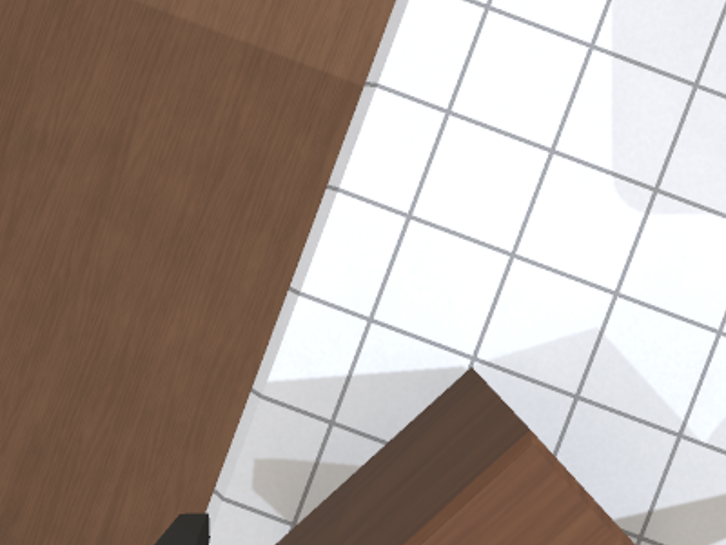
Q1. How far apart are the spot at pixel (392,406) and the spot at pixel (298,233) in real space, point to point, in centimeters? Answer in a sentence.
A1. The vector from the spot at pixel (392,406) to the spot at pixel (298,233) has a length of 83 centimetres.

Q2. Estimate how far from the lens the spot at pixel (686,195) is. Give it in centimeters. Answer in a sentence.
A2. The camera is separated from the spot at pixel (686,195) by 12 centimetres.

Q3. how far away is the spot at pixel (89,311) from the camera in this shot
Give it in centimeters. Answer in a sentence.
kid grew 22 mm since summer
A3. Along the camera's viewing axis, the spot at pixel (89,311) is 94.4 centimetres out.

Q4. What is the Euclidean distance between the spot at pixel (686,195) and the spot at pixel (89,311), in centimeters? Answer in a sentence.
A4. A straight line from the spot at pixel (686,195) to the spot at pixel (89,311) would be 91.5 centimetres long.

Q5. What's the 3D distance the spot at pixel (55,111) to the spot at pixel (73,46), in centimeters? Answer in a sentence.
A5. Measured point to point, the spot at pixel (55,111) and the spot at pixel (73,46) are 8.4 centimetres apart.

